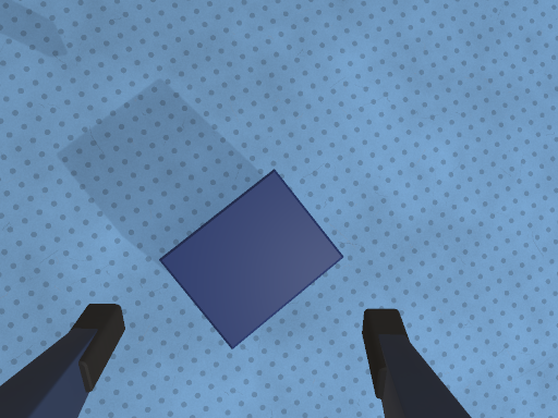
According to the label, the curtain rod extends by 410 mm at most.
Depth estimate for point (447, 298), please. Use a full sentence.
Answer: Relative to the camera, point (447, 298) sits at a depth of 243 mm.
